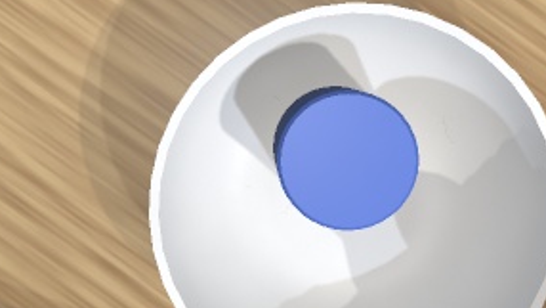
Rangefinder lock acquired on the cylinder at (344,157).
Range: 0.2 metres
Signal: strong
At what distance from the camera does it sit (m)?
0.2m
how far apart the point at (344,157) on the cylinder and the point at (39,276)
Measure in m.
0.119m
